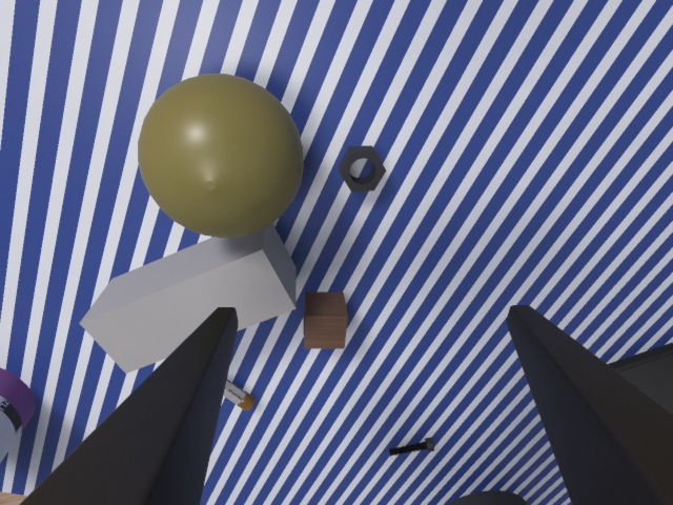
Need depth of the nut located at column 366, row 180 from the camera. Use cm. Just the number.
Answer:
19.9
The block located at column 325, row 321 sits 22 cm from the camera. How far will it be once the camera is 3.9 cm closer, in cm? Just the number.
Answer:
18.1
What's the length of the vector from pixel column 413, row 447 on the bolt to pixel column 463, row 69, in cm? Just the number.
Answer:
25.6
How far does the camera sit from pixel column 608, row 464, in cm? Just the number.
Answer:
8.6
